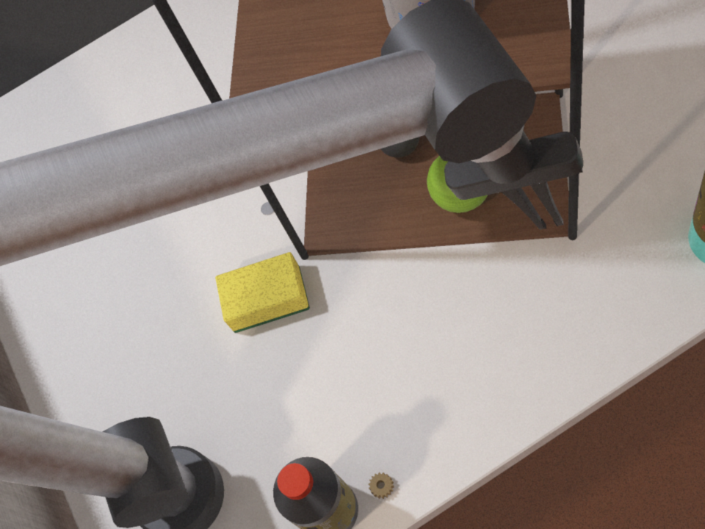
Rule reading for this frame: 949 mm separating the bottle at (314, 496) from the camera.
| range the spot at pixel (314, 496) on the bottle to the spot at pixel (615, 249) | 494 mm |
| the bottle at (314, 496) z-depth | 949 mm |
